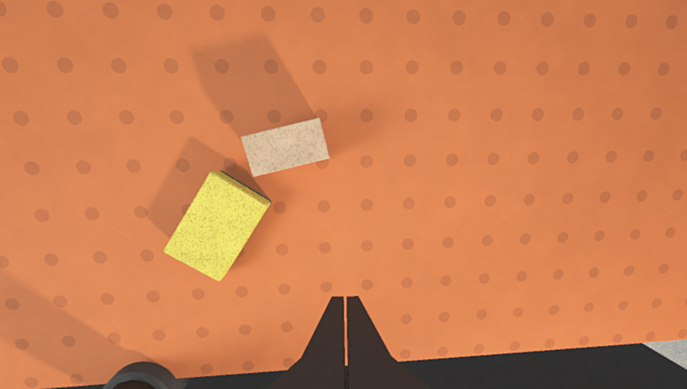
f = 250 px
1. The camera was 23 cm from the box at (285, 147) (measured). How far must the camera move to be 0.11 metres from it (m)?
That comes to 0.12 metres.
